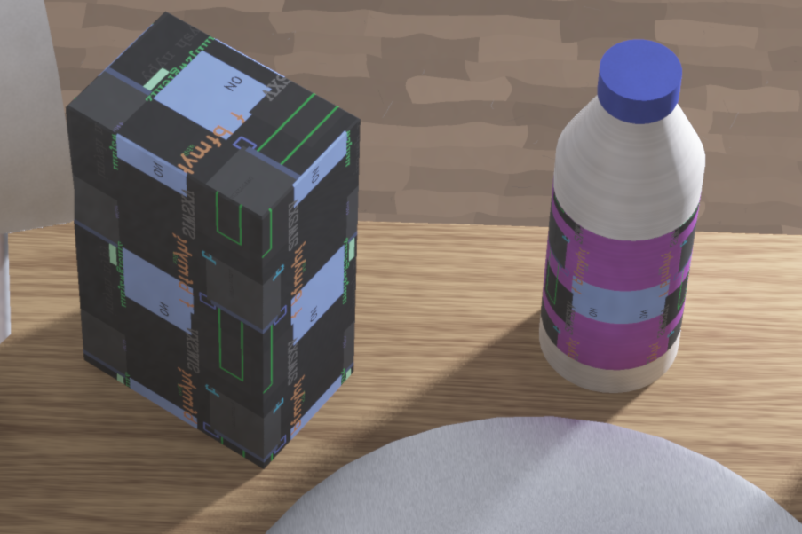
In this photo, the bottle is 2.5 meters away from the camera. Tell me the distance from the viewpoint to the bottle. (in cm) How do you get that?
Depth = 250.0 cm (from the question)
Answer: 250.0 cm
